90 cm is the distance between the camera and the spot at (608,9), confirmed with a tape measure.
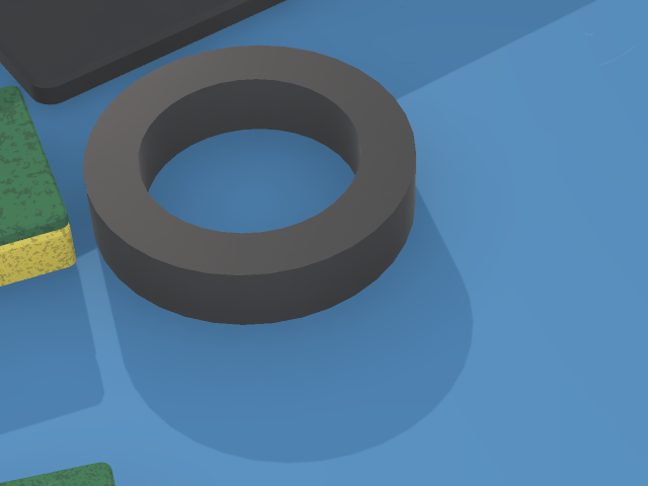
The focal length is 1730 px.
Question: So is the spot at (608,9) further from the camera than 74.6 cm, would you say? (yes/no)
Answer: Yes

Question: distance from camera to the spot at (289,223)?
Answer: 80 cm

